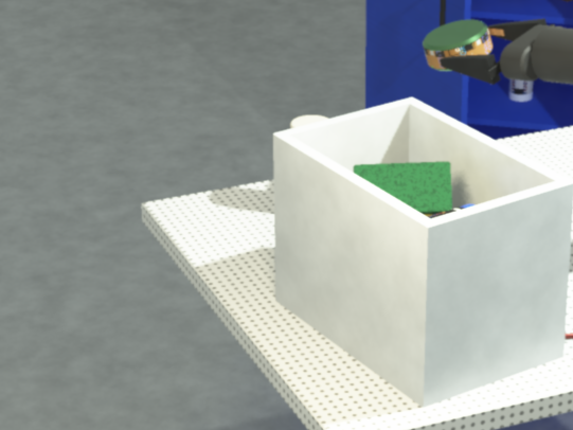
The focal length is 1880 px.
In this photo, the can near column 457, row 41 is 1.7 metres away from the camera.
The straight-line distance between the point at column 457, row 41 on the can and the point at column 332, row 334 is 0.31 metres.
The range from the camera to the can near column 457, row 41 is 1.7 metres.
